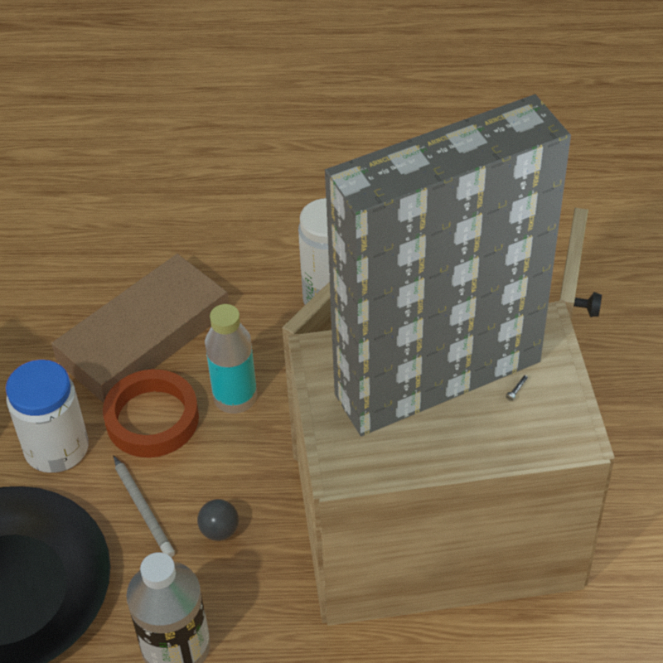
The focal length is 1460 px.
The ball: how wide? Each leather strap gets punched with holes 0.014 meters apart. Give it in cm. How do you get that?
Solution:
Depth ≈ 147.7 cm
Opposite edges: (197, 520), (238, 520)
Size in pixels = 238 − 197 = 41 px
Actual size = depth × size in pixels ÷ focal length = 147.7 × 41 ÷ 1460 = 4.1 cm
